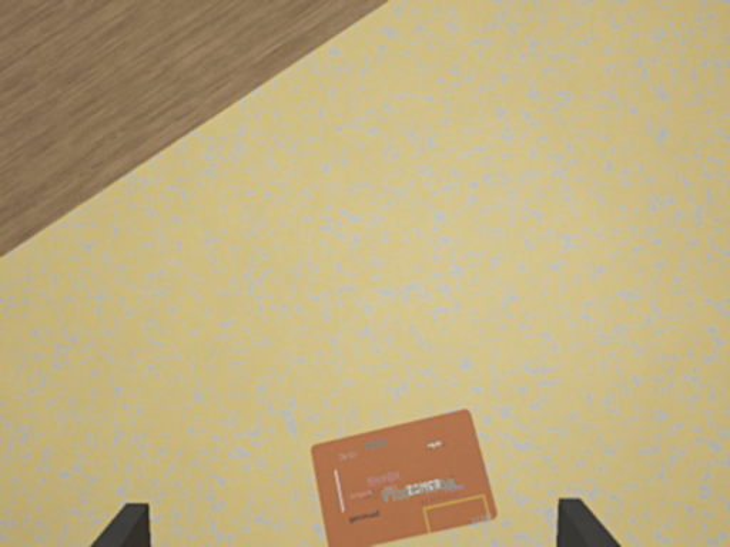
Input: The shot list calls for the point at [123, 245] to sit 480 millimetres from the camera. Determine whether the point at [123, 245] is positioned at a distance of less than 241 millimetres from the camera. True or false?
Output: False
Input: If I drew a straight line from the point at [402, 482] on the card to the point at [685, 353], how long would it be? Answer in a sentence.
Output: I get 154 millimetres.
